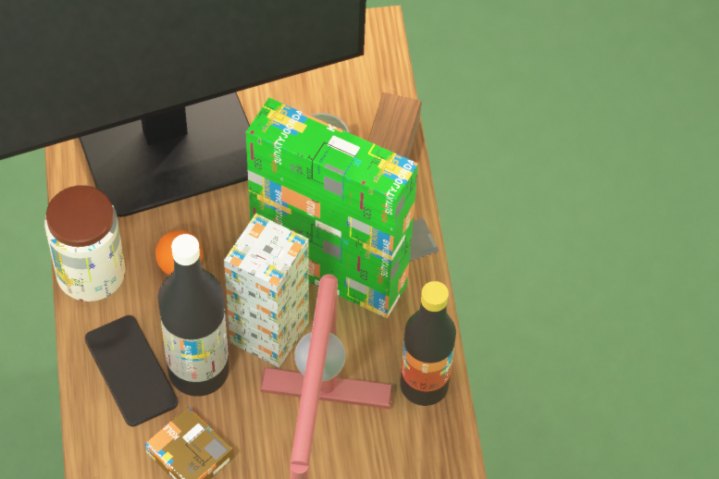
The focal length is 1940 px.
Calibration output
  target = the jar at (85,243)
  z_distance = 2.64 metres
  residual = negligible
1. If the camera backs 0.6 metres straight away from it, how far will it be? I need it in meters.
3.24 metres
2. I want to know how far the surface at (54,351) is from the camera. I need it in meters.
3.61 metres
